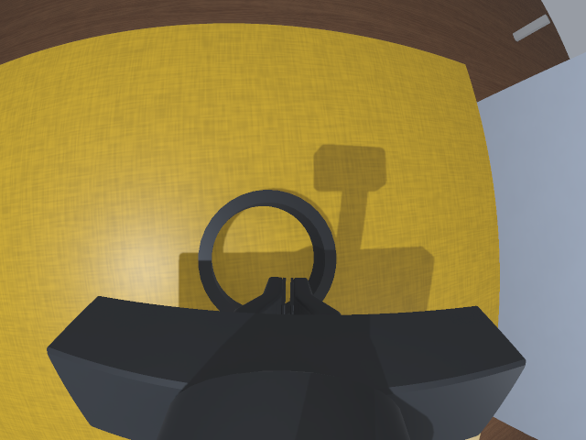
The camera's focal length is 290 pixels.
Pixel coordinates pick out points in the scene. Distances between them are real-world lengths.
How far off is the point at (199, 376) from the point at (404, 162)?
23.7 cm.
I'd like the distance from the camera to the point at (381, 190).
23.6 cm.
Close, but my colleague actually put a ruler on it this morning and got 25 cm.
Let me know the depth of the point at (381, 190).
25 cm.
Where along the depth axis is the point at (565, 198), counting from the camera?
30.2 cm.
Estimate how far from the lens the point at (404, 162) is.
25.9 cm.
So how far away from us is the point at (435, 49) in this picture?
139.1 cm.
